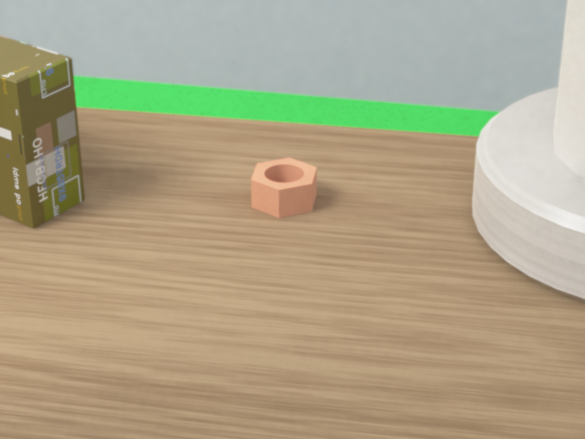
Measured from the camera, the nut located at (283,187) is 0.54 m away.
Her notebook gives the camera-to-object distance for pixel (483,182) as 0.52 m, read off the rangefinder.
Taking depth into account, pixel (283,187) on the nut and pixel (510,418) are 0.156 m apart.
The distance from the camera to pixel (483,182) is 0.52 m.
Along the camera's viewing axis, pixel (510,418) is 0.433 m out.
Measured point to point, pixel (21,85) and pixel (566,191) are 0.215 m apart.
